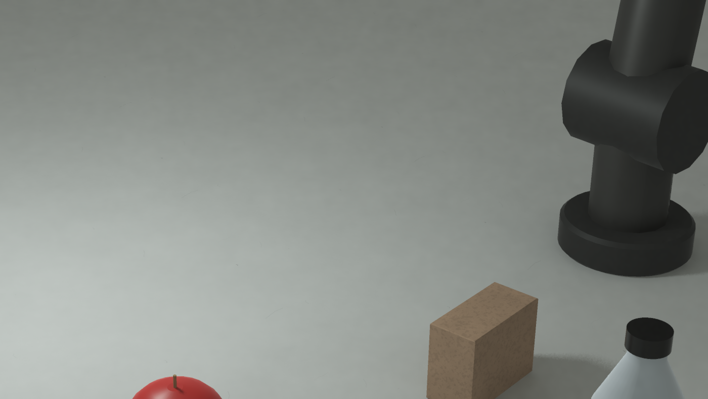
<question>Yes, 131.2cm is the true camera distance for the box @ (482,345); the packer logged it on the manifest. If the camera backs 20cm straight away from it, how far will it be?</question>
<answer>151.2cm.</answer>
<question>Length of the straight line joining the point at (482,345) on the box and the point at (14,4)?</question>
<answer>133.7cm.</answer>
